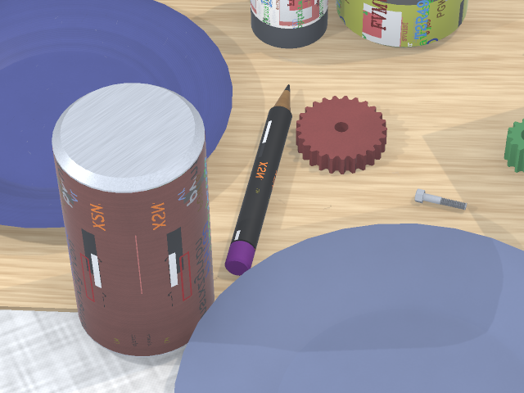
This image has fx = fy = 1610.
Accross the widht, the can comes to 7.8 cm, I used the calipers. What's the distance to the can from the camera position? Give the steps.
True size: about 7.8 cm (as stated)
Endpoints: (65, 230), (209, 209)
Apparent size = sqrt((209 - 65)^2 + (230 - 209)^2) = 146 px
Depth = focal length * true size / apparent size = 1610 * 7.8 / 146 = 86.0 cm
